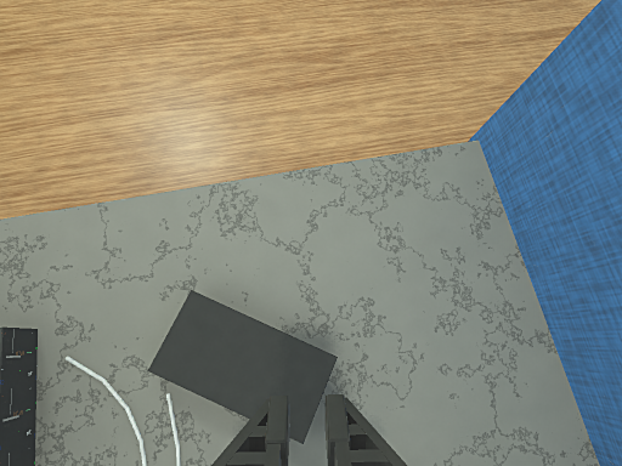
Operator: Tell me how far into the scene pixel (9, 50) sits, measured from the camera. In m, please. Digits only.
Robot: 1.204
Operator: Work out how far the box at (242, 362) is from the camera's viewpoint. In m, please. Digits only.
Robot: 0.372
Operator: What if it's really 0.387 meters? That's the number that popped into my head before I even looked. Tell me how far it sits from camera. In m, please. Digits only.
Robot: 0.372
